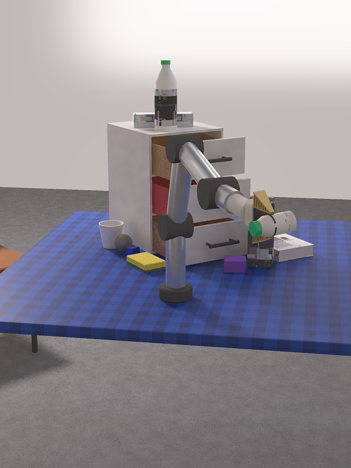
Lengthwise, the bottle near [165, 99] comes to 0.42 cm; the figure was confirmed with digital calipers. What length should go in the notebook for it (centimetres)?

0.42 cm can't be right. It looks like about 21 cm.

